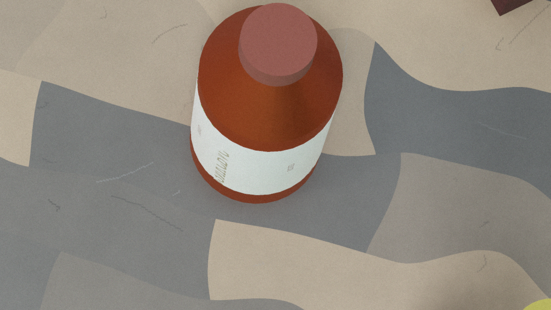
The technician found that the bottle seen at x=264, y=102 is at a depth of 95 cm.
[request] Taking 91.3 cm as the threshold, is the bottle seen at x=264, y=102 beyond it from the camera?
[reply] yep
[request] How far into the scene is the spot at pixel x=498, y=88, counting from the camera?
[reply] 108.6 cm
